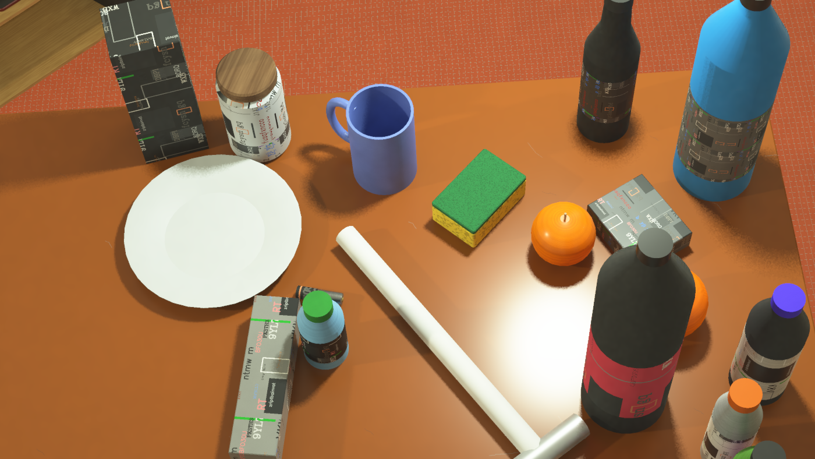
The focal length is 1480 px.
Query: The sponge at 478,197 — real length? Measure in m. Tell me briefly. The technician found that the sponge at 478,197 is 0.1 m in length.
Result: 0.1 m.
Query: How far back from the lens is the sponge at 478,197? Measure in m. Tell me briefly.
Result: That's 1.61 m.
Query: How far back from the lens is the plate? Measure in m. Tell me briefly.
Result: The camera is 1.64 m from the plate.
